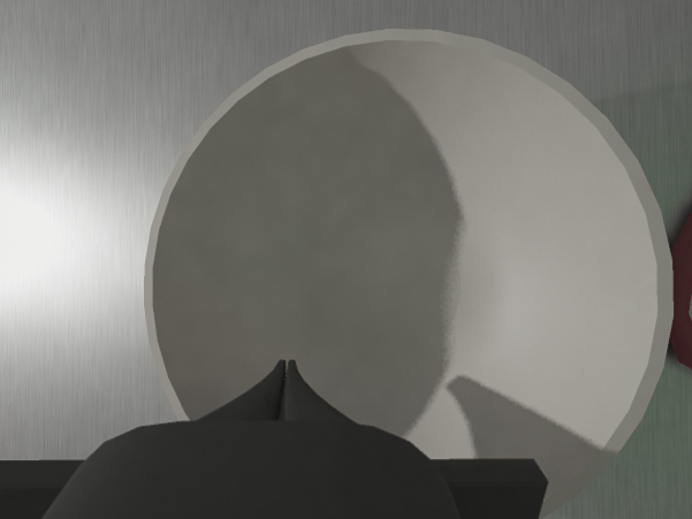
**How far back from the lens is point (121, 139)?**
Close to 17 cm.

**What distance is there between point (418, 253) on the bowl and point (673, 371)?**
My estimate is 8.7 cm.

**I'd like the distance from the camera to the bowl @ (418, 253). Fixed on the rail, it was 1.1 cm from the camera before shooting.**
About 13.9 cm, going by the photo. Is 1.1 cm a typo?

